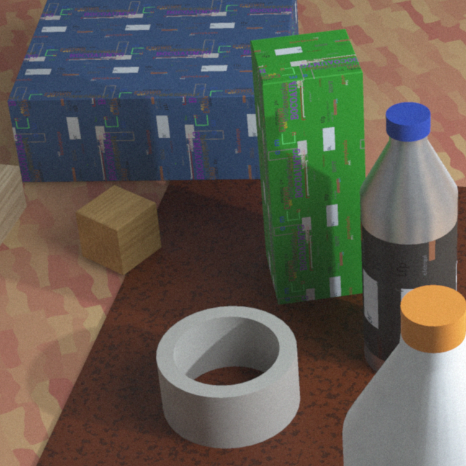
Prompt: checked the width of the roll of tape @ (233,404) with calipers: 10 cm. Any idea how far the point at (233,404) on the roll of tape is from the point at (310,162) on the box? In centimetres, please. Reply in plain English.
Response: Straight line: 20 cm.

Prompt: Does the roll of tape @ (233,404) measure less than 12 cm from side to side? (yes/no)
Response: Yes.

